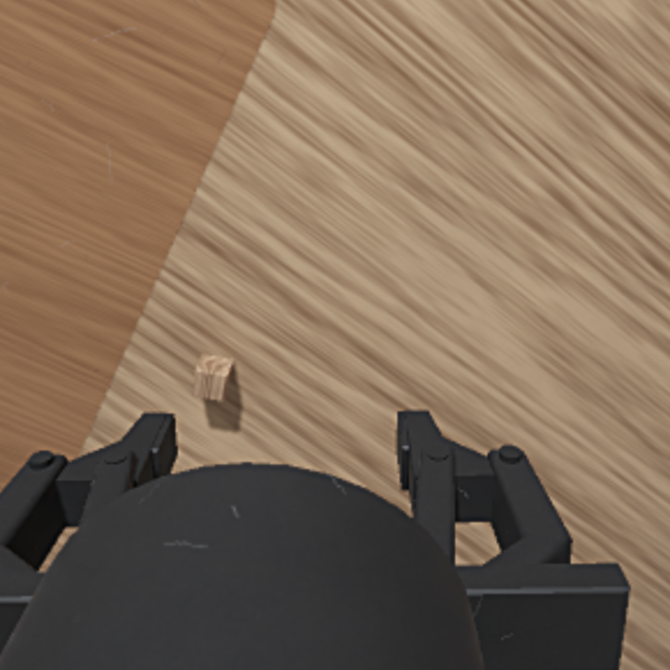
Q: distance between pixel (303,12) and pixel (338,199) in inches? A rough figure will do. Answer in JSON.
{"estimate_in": 4}

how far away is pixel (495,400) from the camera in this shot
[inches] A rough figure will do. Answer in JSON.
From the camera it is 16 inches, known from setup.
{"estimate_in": 16}

